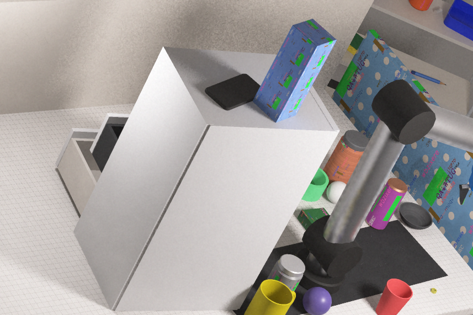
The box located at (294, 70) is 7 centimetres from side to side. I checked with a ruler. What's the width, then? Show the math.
True size = 7.0 cm (your figure)
Answer: 7.0 cm
